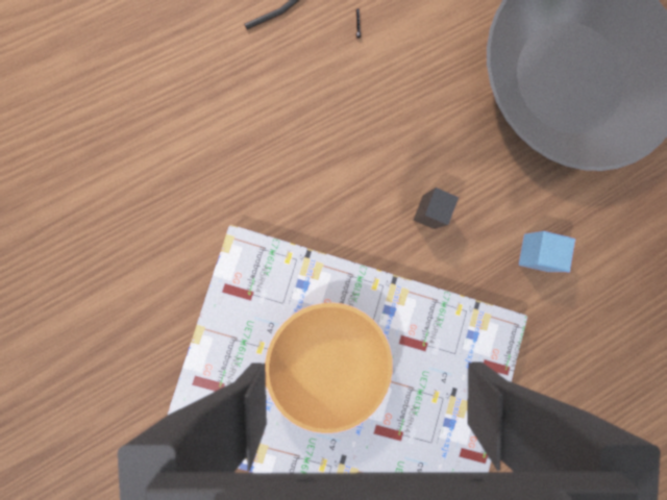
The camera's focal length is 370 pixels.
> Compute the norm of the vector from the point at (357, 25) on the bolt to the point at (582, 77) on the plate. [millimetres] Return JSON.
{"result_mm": 204}
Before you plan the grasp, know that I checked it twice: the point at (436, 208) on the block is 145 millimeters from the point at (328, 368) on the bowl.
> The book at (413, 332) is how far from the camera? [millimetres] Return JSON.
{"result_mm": 286}
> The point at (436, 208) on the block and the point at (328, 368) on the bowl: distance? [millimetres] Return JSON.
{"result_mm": 145}
